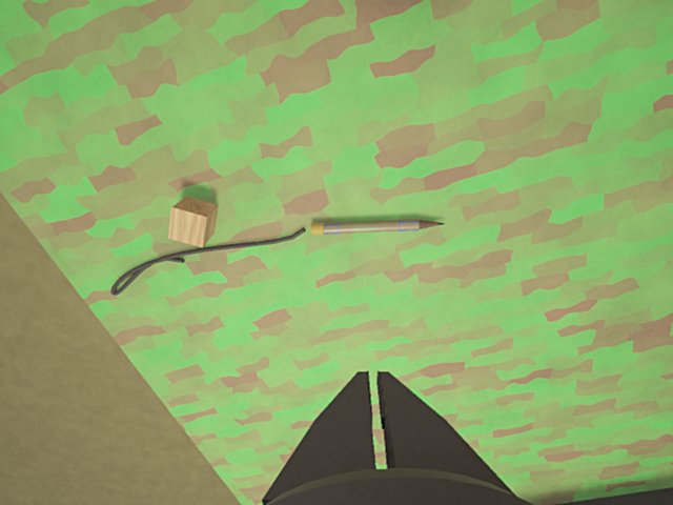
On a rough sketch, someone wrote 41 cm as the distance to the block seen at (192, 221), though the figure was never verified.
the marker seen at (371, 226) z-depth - 36.5 cm
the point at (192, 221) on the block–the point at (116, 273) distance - 14.5 cm
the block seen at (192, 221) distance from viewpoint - 34.7 cm
